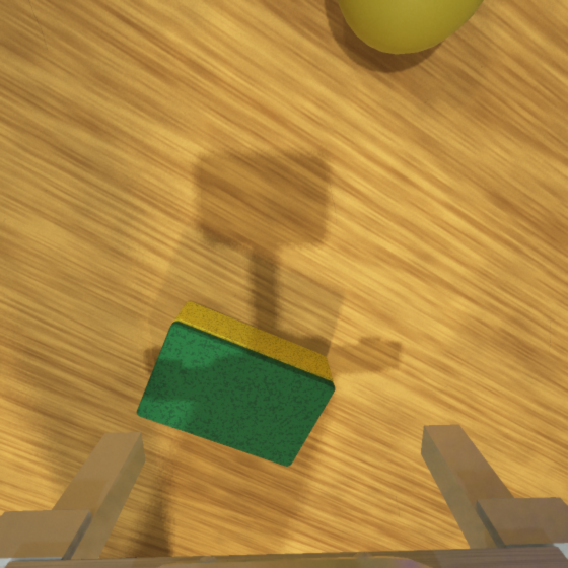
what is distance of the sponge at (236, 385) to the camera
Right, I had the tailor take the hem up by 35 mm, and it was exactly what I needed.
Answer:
Around 213 mm.
